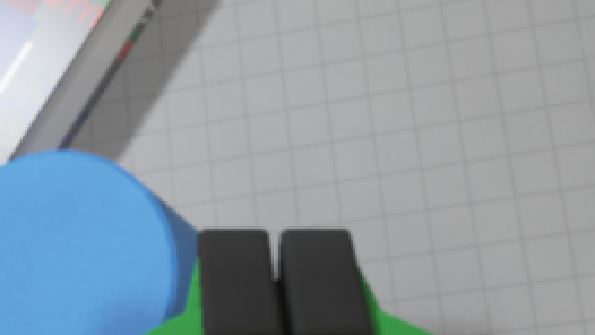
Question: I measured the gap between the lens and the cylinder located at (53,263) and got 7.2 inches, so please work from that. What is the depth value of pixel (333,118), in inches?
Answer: 9.7 inches

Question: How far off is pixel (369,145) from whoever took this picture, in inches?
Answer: 9.6 inches

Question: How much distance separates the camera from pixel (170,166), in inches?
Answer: 9.9 inches

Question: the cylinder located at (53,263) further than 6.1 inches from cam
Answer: yep

